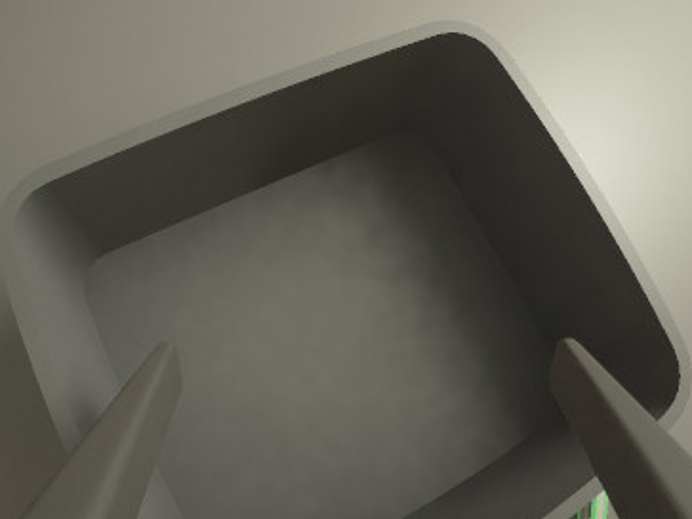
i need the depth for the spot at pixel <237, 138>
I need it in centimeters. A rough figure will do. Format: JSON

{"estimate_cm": 14}

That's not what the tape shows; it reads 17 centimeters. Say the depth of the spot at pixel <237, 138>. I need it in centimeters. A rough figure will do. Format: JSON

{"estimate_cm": 17}

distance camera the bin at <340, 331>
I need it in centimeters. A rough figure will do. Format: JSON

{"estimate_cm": 21}

